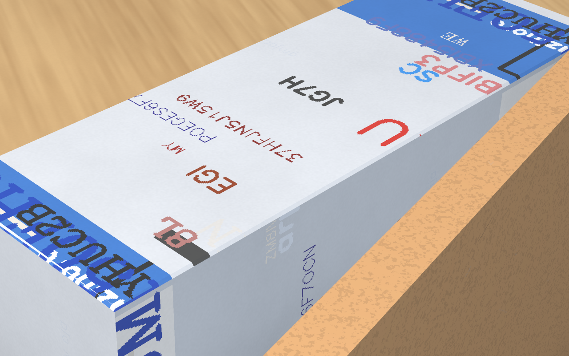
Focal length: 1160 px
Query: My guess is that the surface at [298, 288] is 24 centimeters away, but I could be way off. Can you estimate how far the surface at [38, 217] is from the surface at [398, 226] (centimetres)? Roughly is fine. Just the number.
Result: 12
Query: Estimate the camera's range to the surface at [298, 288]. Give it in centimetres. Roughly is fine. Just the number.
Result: 32
